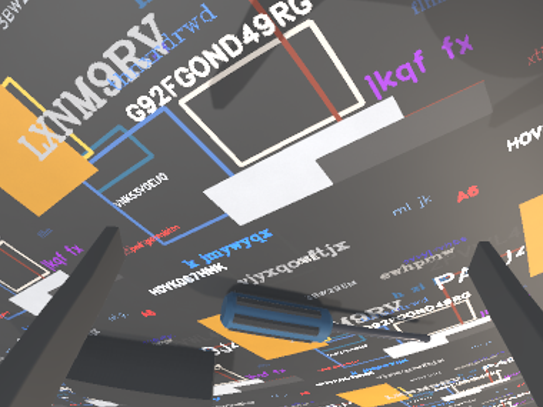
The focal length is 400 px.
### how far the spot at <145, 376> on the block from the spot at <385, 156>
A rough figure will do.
I'd say 25 centimetres.

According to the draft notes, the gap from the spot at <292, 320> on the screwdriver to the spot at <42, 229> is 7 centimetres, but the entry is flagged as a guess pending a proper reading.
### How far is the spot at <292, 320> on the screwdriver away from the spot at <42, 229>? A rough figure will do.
Looks like 16 centimetres.

